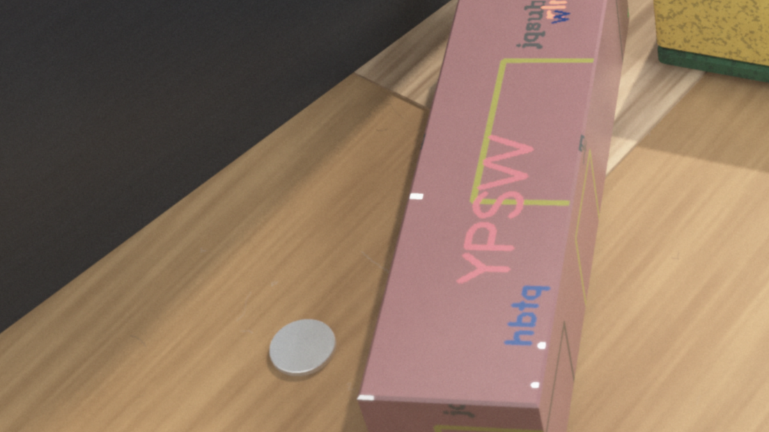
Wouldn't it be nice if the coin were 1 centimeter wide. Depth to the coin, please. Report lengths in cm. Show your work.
Real size ≈ 1.8 cm
Edges: (271, 358), (334, 336)
Size in the image = √((334 − 271)² + (358 − 336)²) = 67 px
Focal length ≈ 1620 px
Distance = focal length × real size / size in the image = 1620 × 1.8 / 67 = 43.5 cm
